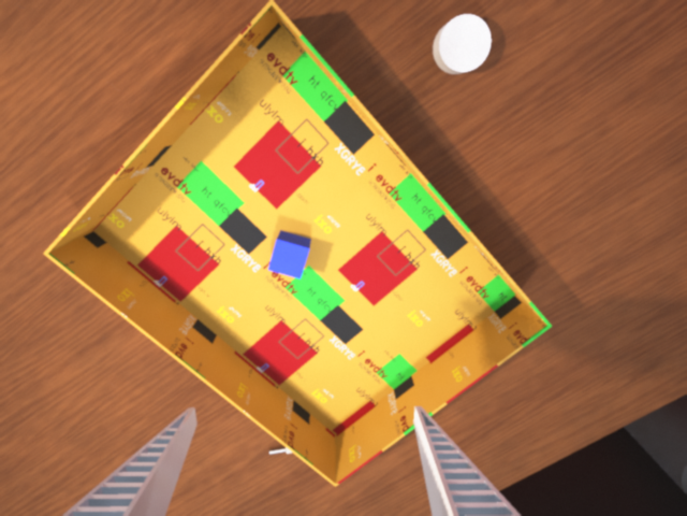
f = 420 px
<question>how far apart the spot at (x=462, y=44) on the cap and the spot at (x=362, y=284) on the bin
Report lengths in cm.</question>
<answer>19.8 cm</answer>
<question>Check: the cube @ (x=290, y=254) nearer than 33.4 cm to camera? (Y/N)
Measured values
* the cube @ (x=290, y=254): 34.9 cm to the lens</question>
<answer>N</answer>
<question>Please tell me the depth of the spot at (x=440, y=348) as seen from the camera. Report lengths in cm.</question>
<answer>41.5 cm</answer>
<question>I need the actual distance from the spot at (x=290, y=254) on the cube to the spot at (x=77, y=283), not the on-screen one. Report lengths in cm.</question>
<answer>20.6 cm</answer>
